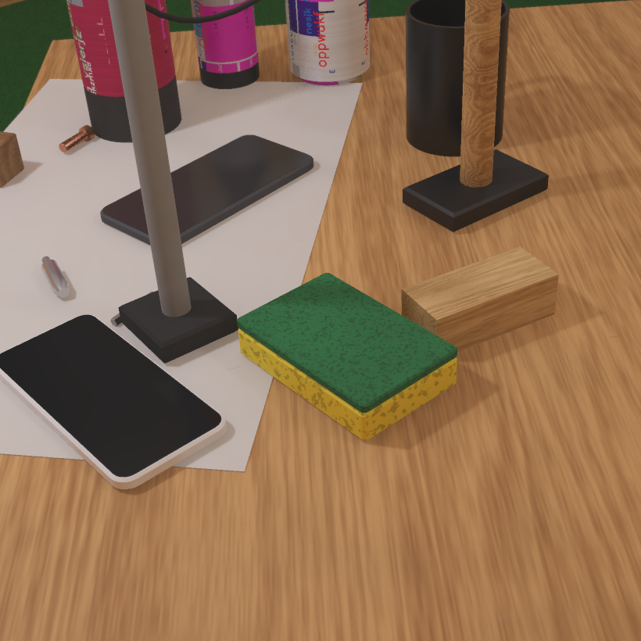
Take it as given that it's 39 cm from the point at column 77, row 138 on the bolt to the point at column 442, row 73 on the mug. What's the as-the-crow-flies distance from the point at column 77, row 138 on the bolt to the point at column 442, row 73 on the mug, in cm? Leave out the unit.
39
